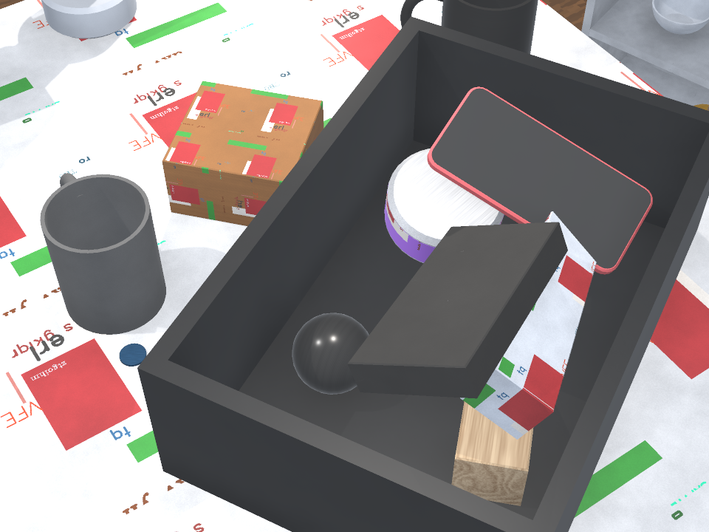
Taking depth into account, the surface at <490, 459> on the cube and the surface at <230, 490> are 7 inches apart.
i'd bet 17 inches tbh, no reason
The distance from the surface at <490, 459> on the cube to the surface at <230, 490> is 7 inches.
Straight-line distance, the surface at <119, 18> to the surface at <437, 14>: 12 inches.
